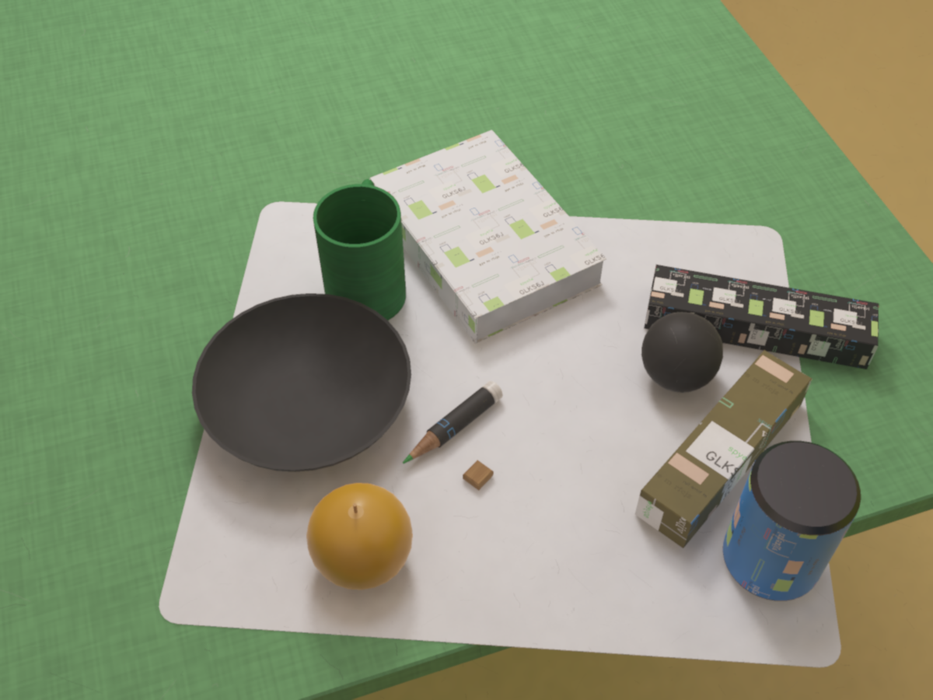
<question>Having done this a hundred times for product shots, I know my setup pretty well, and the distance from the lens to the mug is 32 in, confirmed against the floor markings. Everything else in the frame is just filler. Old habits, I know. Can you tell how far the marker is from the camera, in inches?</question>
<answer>31.4</answer>
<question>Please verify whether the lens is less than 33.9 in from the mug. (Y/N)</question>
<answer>Y</answer>
